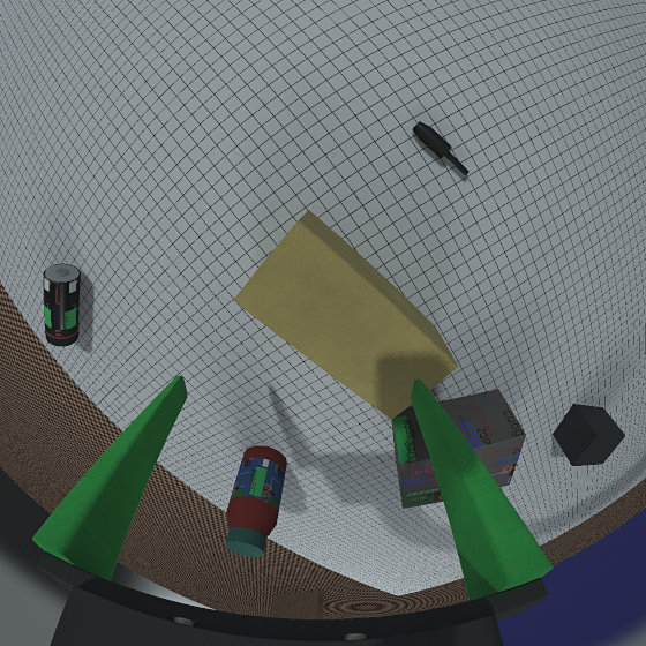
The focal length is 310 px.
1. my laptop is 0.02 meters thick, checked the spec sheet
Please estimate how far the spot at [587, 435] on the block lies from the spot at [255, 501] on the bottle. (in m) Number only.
0.3
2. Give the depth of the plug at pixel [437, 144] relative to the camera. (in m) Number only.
0.15
